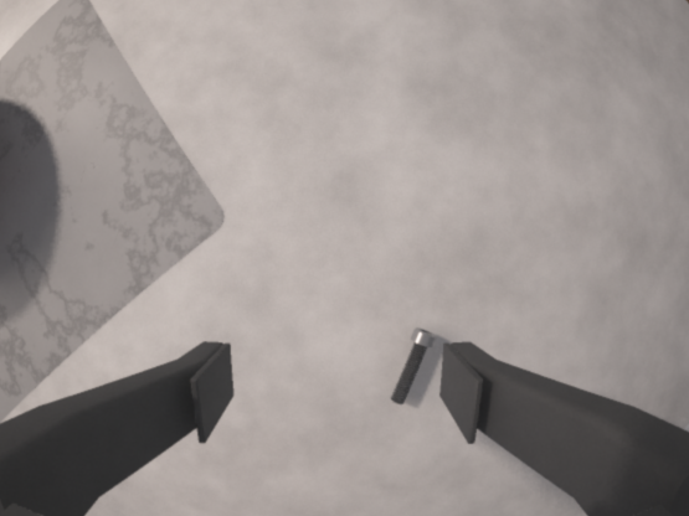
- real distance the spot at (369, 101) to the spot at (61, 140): 229 millimetres
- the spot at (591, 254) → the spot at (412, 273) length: 140 millimetres
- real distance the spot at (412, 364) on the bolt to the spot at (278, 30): 239 millimetres
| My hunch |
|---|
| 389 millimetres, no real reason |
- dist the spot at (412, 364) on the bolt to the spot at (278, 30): 239 millimetres
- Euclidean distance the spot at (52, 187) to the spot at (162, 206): 100 millimetres
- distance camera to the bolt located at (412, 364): 235 millimetres
